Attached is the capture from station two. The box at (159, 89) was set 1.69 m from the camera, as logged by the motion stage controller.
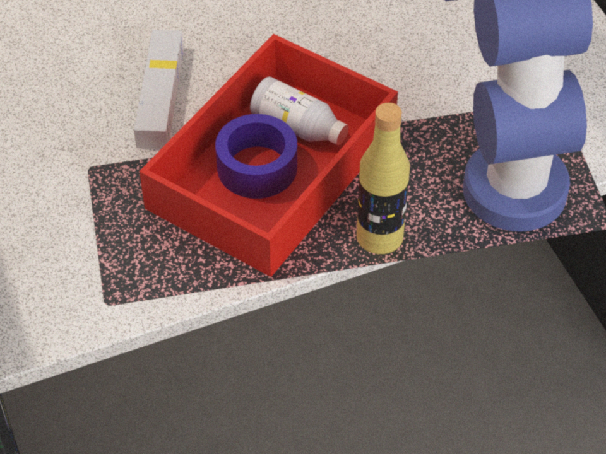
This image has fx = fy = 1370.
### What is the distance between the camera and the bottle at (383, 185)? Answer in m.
1.48 m

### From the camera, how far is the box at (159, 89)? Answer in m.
1.69 m

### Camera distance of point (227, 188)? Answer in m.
1.63 m

